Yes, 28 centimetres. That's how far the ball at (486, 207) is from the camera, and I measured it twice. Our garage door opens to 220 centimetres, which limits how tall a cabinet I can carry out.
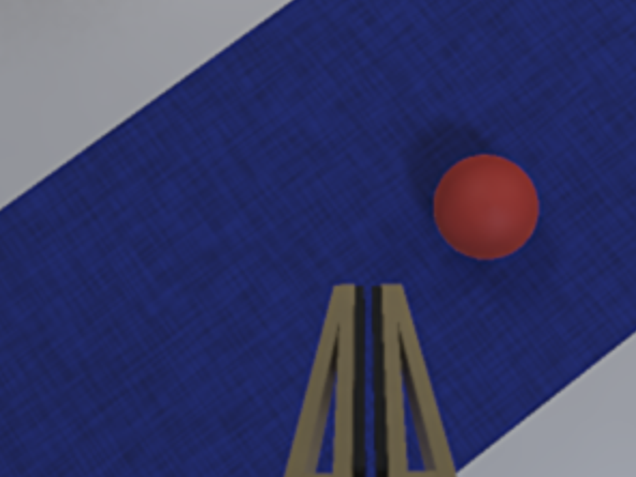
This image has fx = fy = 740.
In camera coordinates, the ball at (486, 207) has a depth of 28 centimetres.
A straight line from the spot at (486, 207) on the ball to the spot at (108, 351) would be 18 centimetres long.
